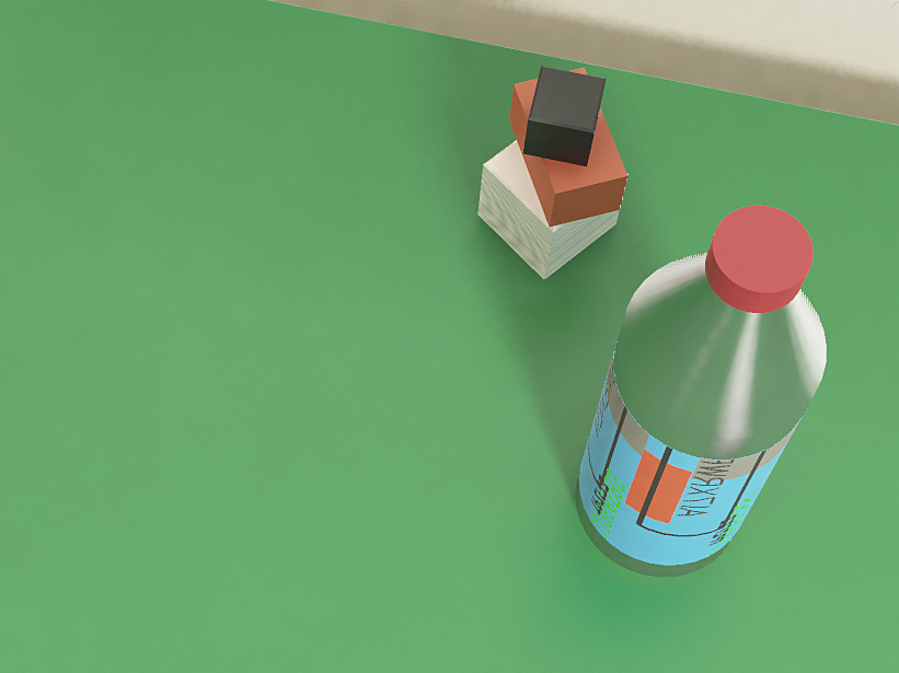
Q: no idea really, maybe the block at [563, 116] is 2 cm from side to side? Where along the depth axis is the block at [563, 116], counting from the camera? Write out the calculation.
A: Real size ≈ 2.5 cm
Edge pixels: (531, 109), (595, 122)
Size in pixels = √((595 - 531)² + (122 - 109)²) = 65 px
Focal length ≈ 1700 px
Distance = focal length × real size / size in pixels = 1700 × 2.5 / 65 = 65.4 cm
